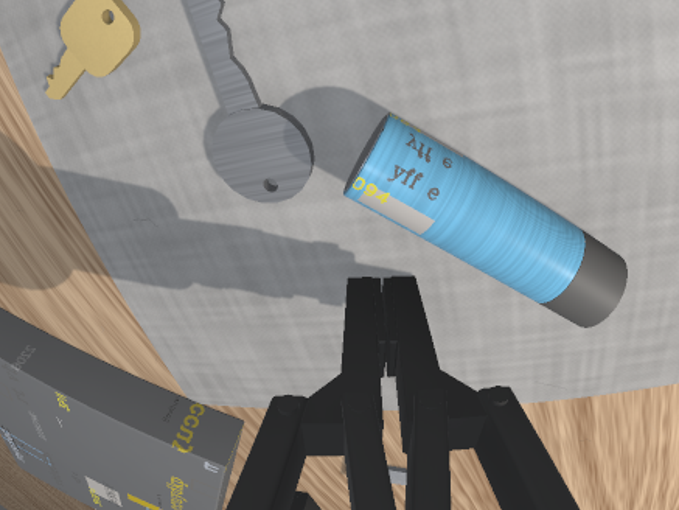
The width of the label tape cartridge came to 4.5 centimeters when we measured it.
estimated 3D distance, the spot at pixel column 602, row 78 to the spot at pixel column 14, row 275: 22 centimeters.
